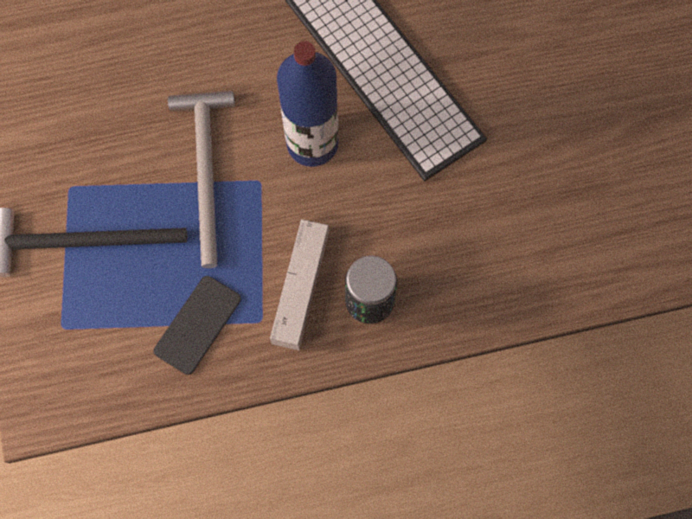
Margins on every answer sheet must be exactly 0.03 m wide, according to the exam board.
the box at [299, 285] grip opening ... 0.05 m
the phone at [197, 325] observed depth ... 1.56 m
